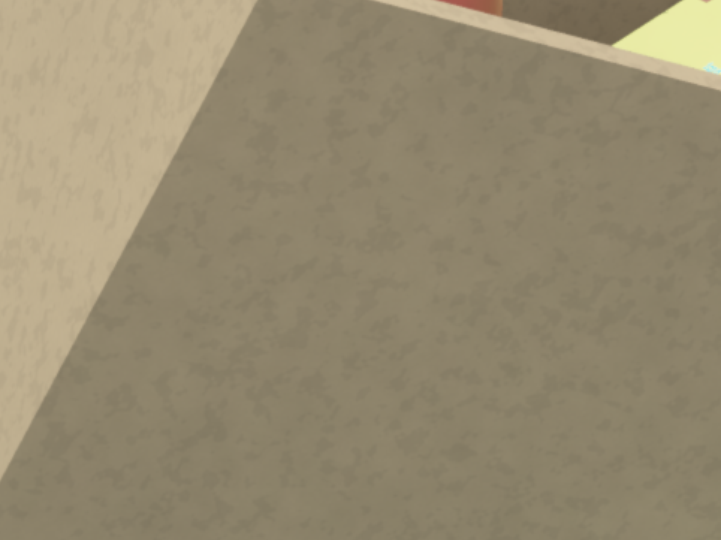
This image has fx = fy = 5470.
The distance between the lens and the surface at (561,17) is 109.4cm.
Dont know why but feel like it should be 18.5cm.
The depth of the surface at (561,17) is 109.4cm.
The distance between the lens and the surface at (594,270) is 73.8cm.
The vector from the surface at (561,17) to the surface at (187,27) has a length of 39cm.
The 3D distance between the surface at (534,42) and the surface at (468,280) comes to 3.9cm.
